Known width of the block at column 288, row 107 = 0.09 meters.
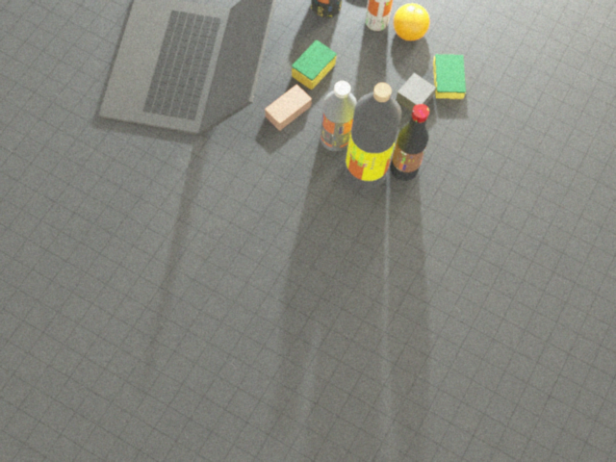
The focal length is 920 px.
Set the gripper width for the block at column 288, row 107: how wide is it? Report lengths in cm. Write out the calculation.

Actual span ~ 9.0 cm (as stated)
Answer: 9.0 cm
